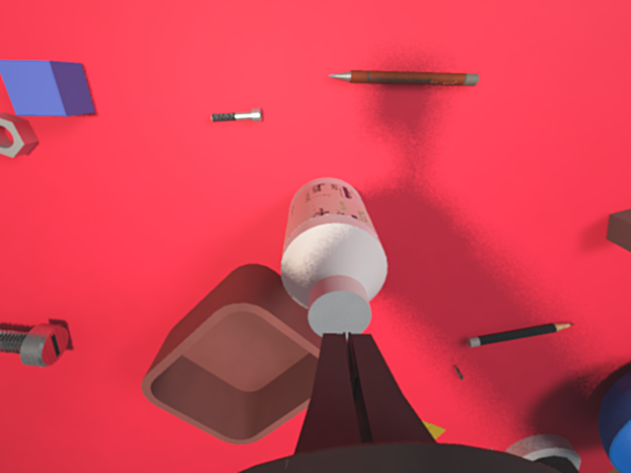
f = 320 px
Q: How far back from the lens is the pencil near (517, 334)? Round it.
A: Roughly 13 inches.
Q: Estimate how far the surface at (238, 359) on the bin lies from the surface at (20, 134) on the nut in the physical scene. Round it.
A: I get 10 inches.
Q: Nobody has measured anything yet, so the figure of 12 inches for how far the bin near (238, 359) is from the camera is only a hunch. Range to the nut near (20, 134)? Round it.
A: That's 9 inches.
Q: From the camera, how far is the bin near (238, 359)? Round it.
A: Looks like 13 inches.
